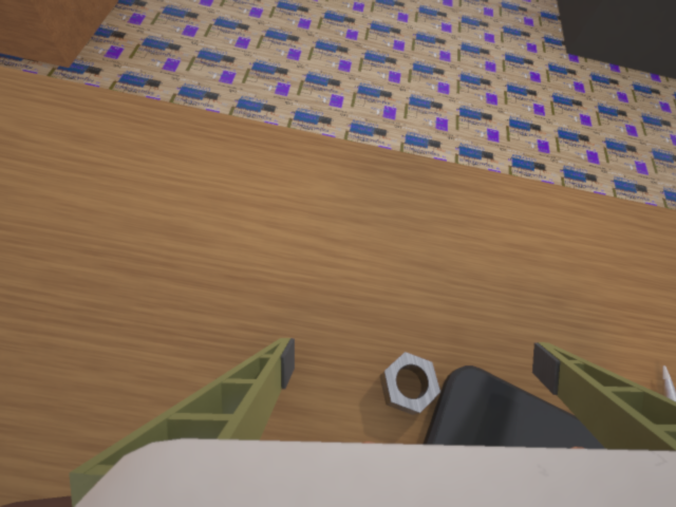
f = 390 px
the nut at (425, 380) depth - 15.2 cm.
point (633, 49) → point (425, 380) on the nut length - 196.7 cm.
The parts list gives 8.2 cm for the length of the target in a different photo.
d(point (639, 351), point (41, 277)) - 25.7 cm.
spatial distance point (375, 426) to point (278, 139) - 14.4 cm.
